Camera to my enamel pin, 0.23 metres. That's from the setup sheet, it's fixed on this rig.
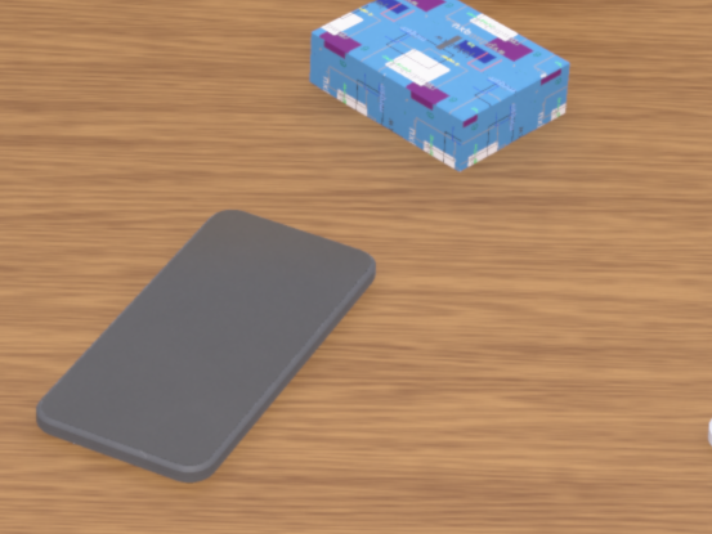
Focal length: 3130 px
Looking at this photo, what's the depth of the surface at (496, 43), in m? 1.36
